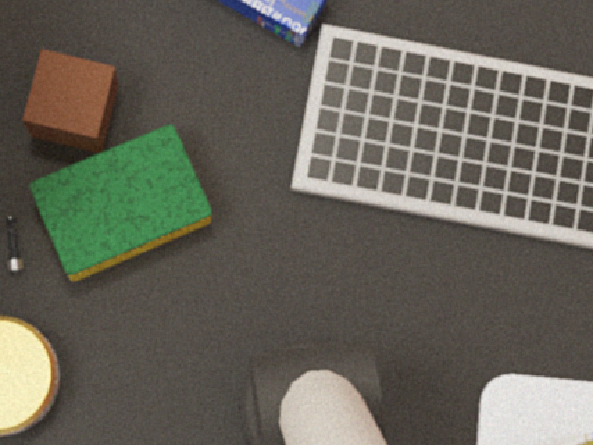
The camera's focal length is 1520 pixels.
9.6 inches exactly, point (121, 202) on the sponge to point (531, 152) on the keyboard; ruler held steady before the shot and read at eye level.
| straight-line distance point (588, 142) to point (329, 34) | 6.6 inches |
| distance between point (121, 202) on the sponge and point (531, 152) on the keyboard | 9.6 inches |
